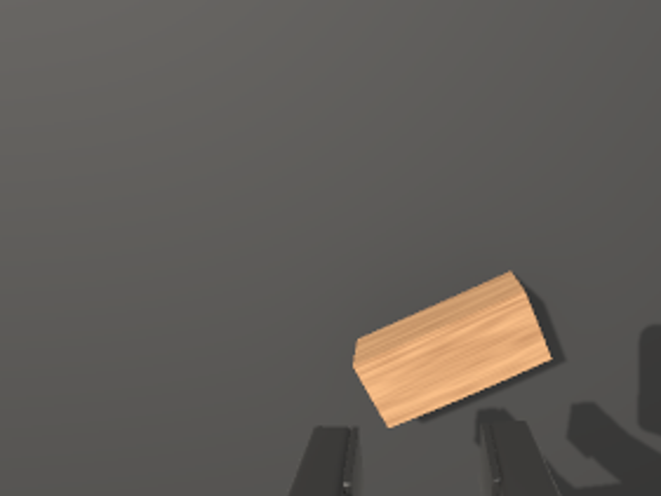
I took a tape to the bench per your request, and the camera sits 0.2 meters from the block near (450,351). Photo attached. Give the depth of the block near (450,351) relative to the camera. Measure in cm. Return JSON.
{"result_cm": 20}

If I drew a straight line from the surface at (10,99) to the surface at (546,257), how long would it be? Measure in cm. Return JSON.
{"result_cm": 26.4}

